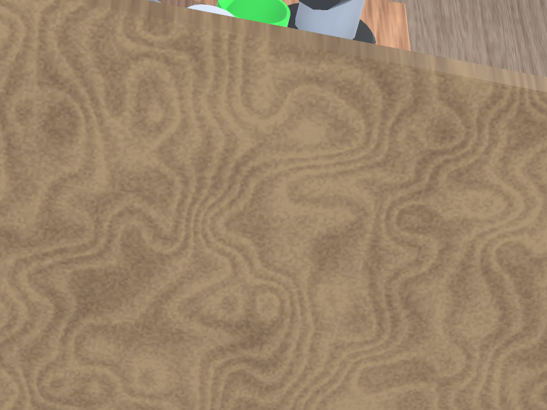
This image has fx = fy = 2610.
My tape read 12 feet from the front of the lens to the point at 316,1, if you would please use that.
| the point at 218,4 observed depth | 11.5 feet |
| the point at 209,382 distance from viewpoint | 8.1 feet |
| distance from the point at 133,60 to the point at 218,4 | 4.1 feet |
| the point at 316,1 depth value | 12 feet |
